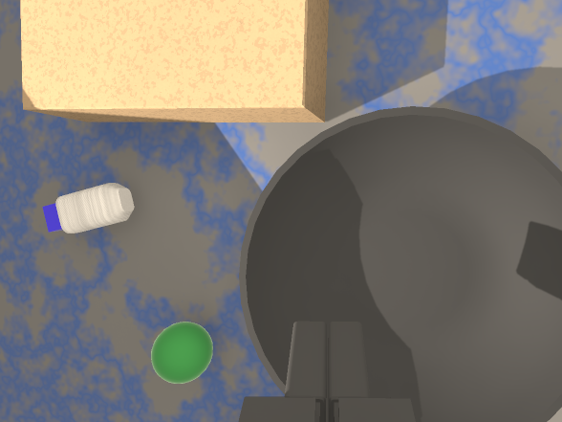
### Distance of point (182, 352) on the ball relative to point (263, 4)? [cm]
about 15.2 centimetres

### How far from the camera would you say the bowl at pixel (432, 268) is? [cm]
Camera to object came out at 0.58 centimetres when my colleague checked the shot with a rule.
That 0.58 centimetres doesn't fit this picture. I'd estimate 16.5 centimetres.

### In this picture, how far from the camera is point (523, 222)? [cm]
about 14.3 centimetres

